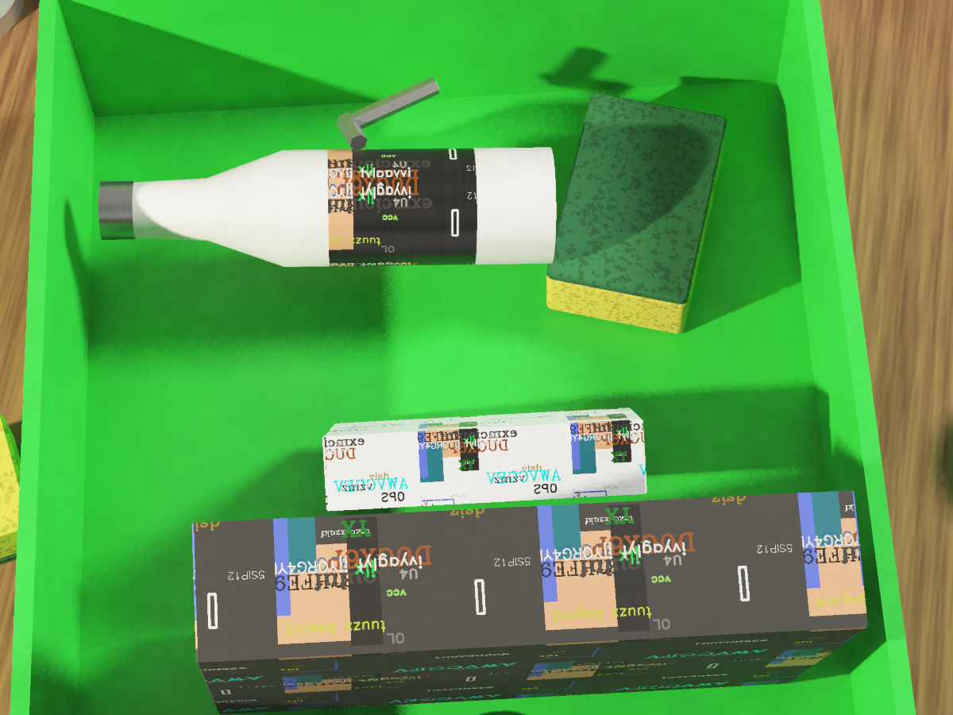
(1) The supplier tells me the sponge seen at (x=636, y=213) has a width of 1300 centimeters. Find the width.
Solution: I think there's been a mix-up: it looks like 7.6 centimeters, not 1300 centimeters.
